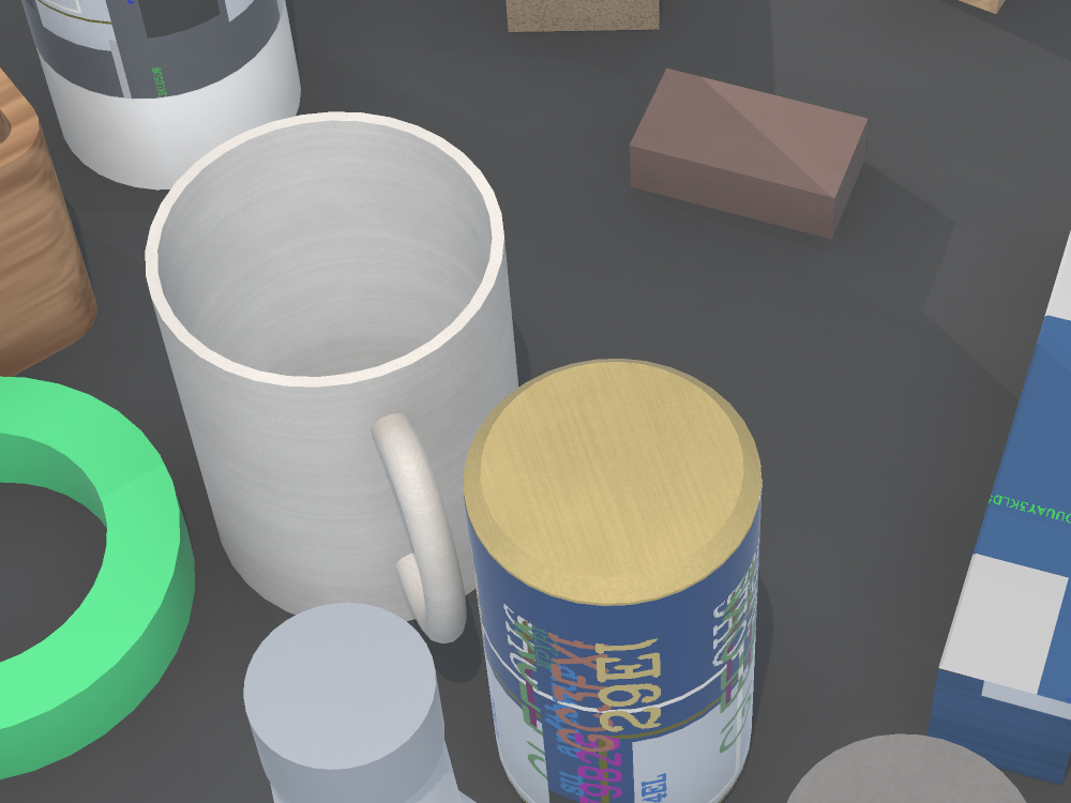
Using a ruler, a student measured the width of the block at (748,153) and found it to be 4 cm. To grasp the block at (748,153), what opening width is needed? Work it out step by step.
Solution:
Real size = 4.0 cm, as given
Answer: 4.0 cm
